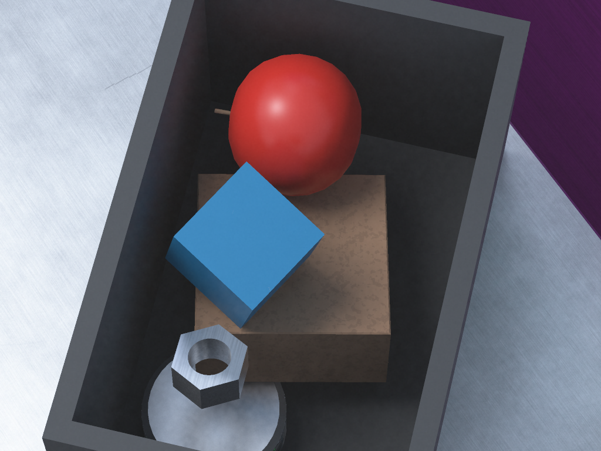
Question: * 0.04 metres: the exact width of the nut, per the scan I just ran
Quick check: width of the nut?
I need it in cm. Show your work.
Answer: Real size = 4.0 cm (given)
So the width is 4.0 cm.
